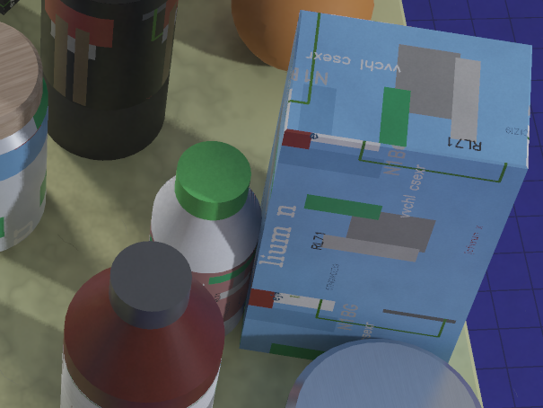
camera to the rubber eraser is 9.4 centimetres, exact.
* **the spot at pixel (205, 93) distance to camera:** 88 centimetres
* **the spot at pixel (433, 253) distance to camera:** 72.5 centimetres
